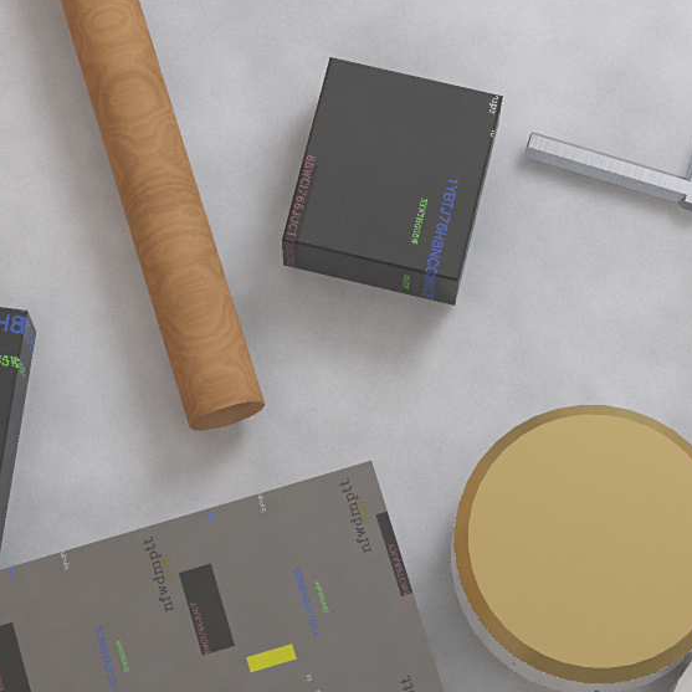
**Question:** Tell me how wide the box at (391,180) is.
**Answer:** The box at (391,180) measures 5.7 centimeters across.

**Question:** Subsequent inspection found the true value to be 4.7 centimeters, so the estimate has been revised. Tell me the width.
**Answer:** The box at (391,180) has a width of 4.7 centimeters.

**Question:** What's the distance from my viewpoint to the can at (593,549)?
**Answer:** Along the camera's viewing axis, the can at (593,549) is 67.7 centimeters out.

